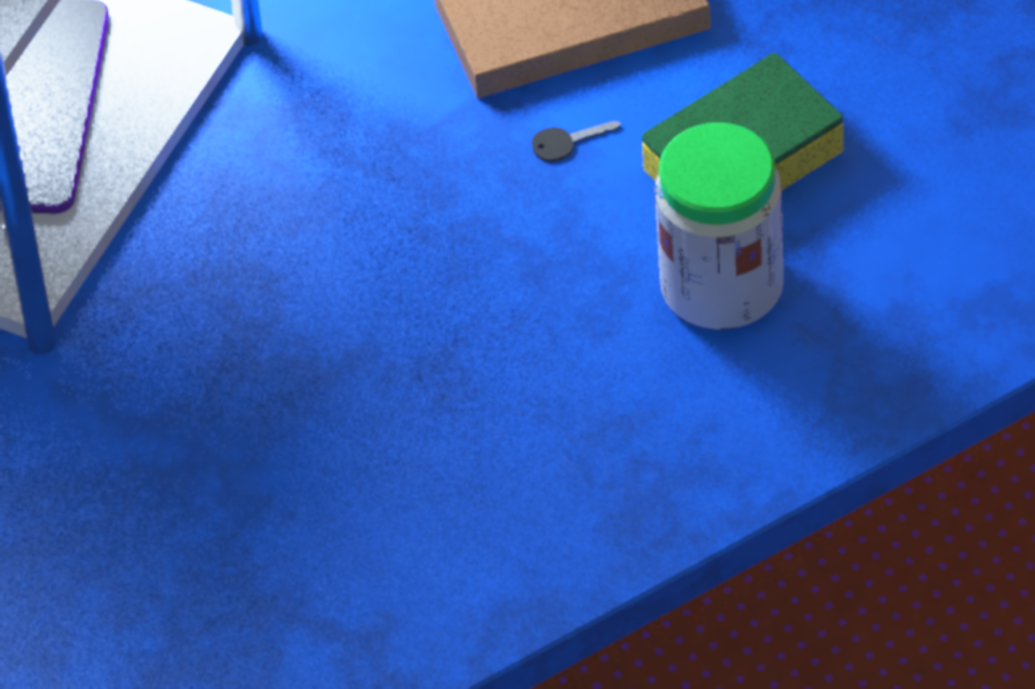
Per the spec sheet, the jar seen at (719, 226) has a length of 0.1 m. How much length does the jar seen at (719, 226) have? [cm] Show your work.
Actual size = 10.0 cm (as stated)
So the length is 10.0 cm.
